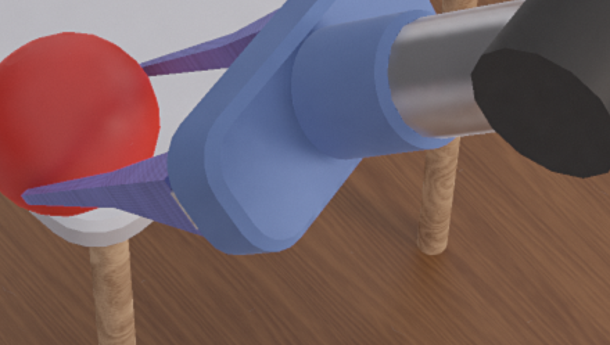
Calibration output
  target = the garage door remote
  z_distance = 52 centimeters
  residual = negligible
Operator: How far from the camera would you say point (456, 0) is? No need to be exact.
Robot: 187 centimeters
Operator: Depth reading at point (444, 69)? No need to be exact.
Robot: 75 centimeters
